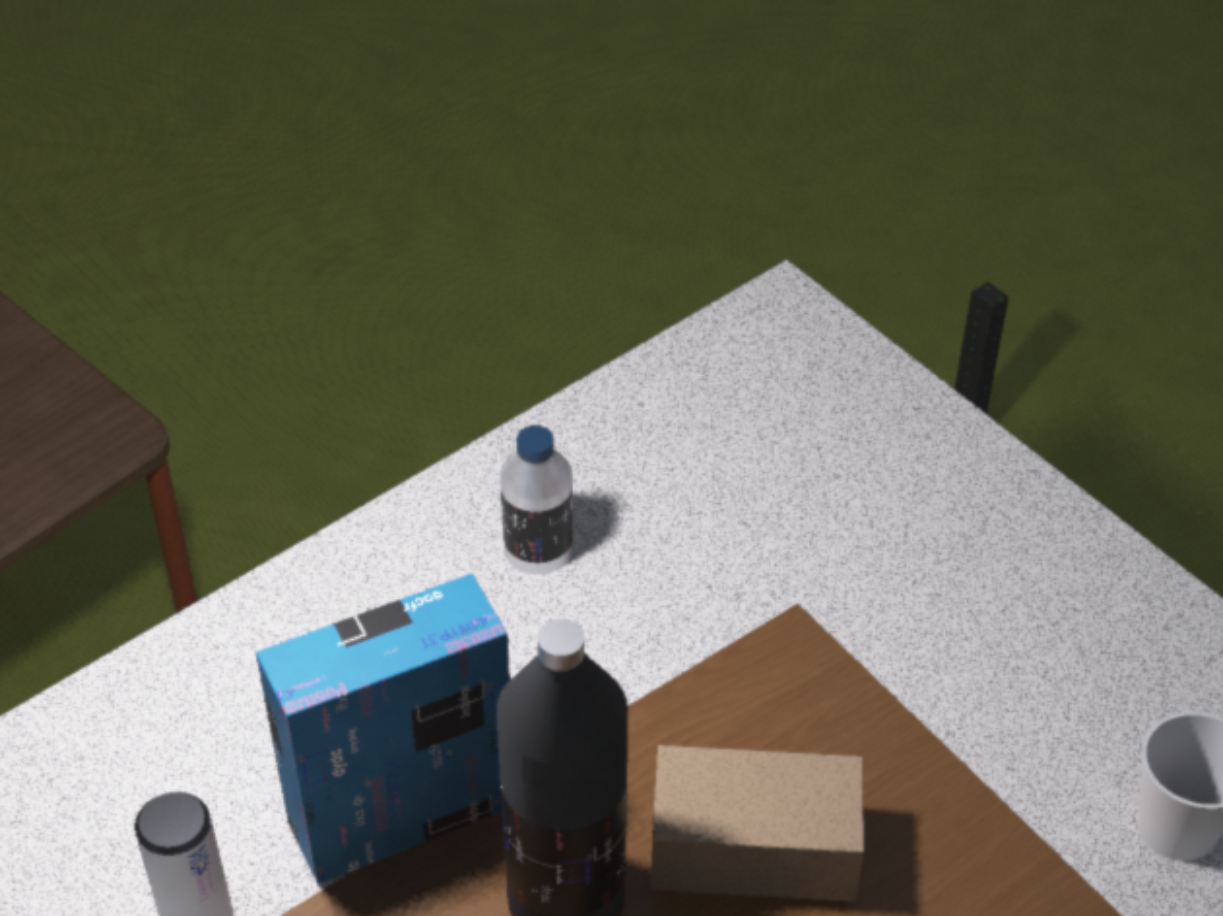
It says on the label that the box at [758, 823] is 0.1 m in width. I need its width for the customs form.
0.1 m wide.
